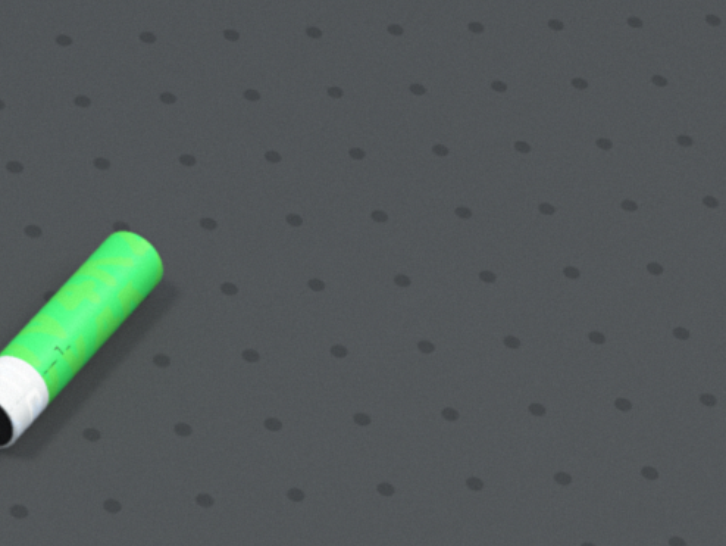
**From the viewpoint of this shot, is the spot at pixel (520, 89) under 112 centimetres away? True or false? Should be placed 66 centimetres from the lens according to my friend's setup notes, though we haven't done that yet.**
True.

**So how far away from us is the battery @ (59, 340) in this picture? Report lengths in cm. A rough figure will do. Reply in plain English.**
In camera coordinates, the battery @ (59, 340) has a depth of 70 centimetres.

